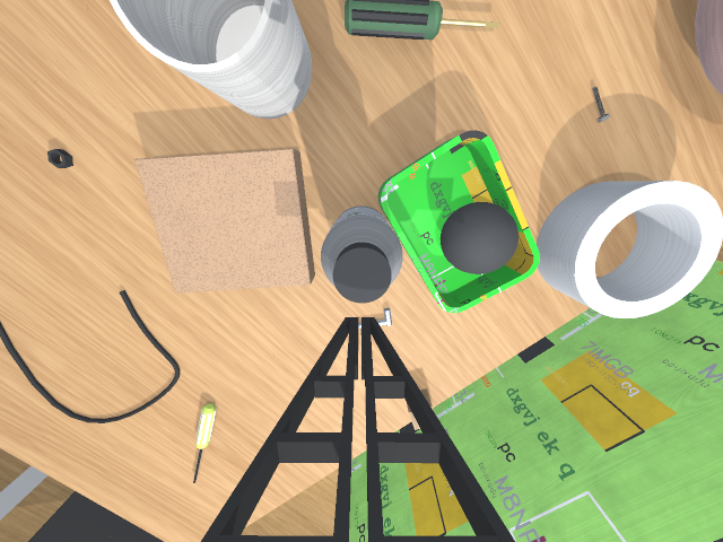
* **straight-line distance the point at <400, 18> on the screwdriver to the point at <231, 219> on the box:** 0.184 metres
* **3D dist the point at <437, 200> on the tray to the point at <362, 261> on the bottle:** 0.13 metres
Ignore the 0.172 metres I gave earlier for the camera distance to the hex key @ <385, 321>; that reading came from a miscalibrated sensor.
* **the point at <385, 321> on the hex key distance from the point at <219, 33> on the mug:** 0.265 metres
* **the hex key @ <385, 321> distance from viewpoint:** 0.265 metres
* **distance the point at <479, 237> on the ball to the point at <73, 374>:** 0.429 metres
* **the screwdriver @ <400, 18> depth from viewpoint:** 0.177 metres
